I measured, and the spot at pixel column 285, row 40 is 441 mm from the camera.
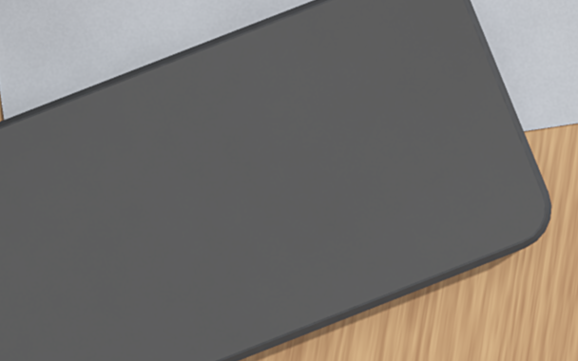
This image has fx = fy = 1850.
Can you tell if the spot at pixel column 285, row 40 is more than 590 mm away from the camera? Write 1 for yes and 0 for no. 0
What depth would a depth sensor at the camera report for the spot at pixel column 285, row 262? roughly 437 mm
